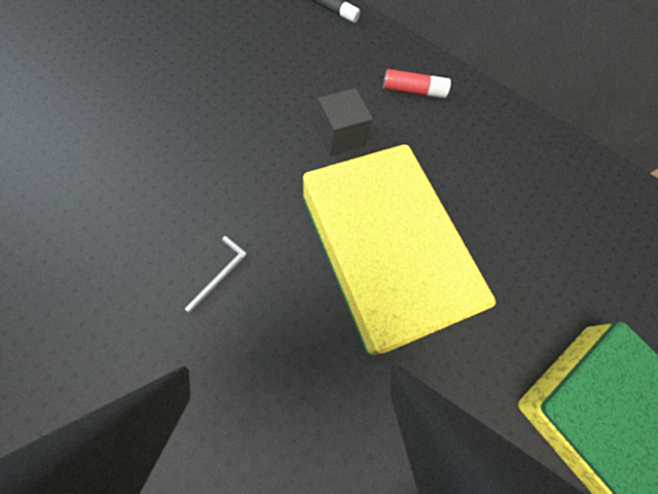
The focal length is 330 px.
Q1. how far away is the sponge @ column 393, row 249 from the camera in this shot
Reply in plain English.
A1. The camera depth at the sponge @ column 393, row 249 is 18.3 centimetres.

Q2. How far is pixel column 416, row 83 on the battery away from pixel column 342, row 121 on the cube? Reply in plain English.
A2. The 3D distance between pixel column 416, row 83 on the battery and pixel column 342, row 121 on the cube comes to 8.4 centimetres.

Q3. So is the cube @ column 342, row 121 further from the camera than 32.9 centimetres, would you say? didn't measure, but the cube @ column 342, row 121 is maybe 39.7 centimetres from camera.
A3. no

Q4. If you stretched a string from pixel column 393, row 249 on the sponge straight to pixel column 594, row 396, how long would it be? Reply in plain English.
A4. In the real scene, pixel column 393, row 249 on the sponge and pixel column 594, row 396 are separated by 12.6 centimetres, point to point.

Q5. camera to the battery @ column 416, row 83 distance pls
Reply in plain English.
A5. The z-distance from the camera to the battery @ column 416, row 83 is 25.3 centimetres.

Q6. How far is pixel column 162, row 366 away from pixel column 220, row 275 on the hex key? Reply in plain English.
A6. Between pixel column 220, row 275 on the hex key and pixel column 162, row 366, the distance is 5.8 centimetres.

